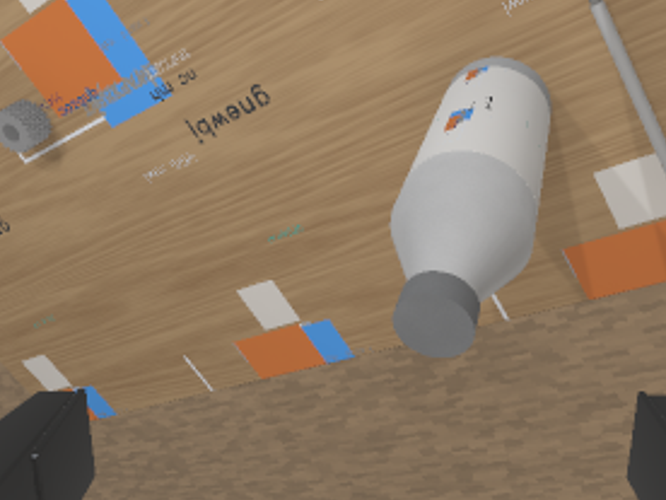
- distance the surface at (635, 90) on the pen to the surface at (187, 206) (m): 0.32
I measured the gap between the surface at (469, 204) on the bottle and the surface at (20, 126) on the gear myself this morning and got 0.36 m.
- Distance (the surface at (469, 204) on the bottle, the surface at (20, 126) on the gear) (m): 0.36
